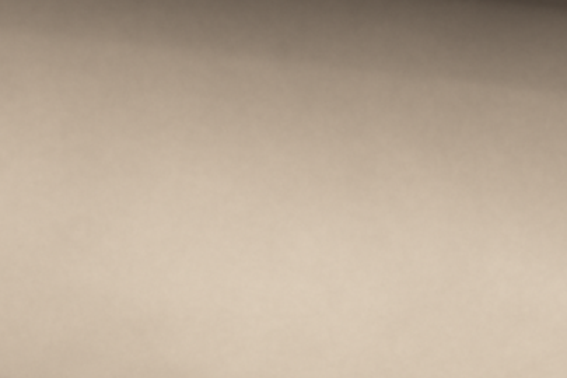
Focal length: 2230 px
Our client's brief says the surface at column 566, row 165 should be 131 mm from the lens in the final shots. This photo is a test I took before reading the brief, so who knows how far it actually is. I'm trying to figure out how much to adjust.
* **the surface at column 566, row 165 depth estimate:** 291 mm
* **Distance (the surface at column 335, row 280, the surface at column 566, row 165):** 34 mm
